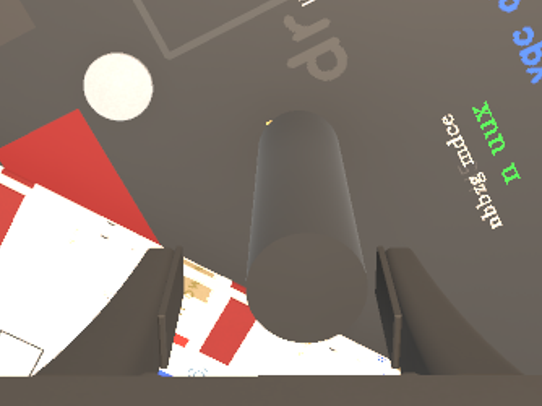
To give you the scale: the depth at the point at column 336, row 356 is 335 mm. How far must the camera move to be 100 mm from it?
235 mm
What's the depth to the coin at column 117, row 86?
approximately 308 mm
